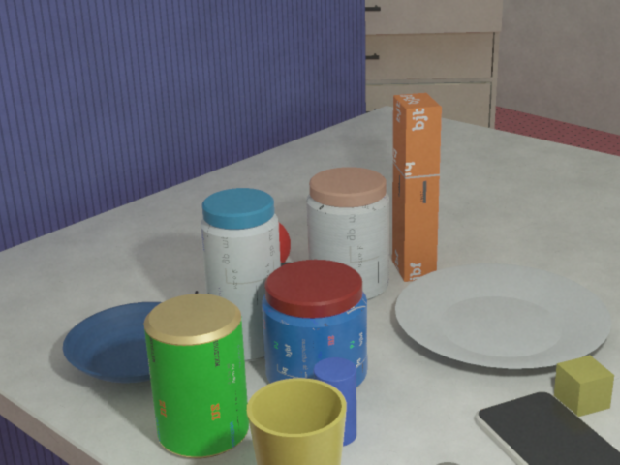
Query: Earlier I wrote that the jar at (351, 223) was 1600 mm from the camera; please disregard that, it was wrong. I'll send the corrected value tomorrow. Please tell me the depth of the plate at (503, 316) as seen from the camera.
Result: 889 mm
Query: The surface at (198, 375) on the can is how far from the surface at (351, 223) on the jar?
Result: 269 mm
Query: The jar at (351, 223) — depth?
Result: 887 mm
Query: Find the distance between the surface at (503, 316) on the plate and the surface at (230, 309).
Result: 313 mm
